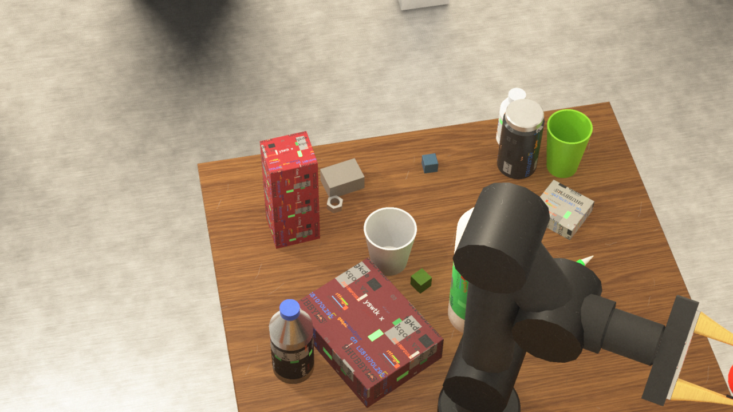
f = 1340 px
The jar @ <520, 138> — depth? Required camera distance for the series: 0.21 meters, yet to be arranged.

Looks like 2.27 meters.

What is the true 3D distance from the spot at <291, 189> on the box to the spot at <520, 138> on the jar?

That's roughly 0.41 meters.

